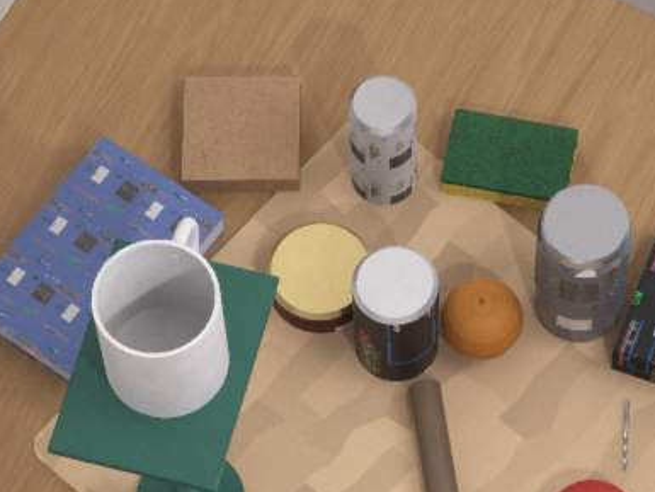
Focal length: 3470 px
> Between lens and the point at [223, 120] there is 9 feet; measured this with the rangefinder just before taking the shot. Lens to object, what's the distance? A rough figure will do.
9 feet
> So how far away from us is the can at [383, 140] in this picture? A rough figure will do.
9 feet
